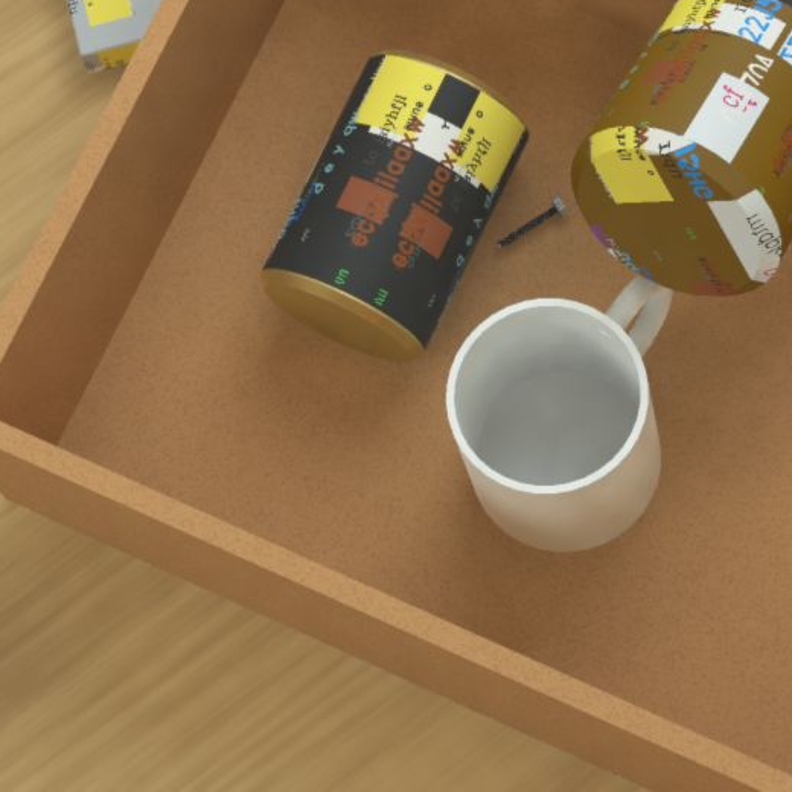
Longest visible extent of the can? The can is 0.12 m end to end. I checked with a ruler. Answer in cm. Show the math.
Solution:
Physical size = 12.0 cm, as given
So the length is 12.0 cm.
